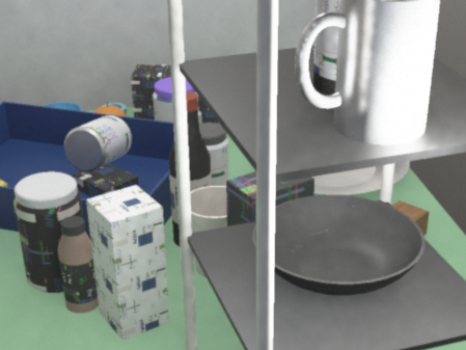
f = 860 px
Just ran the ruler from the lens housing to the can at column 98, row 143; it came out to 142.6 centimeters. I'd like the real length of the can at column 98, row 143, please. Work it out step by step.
Depth = 142.6 cm (your figure)
Endpoints: (66, 158), (128, 127)
Apparent size = √((128 - 66)² + (158 - 127)²) = 69 px
Physical size = depth · apparent size / focal length = 142.6 · 69 / 860 = 11.4 cm
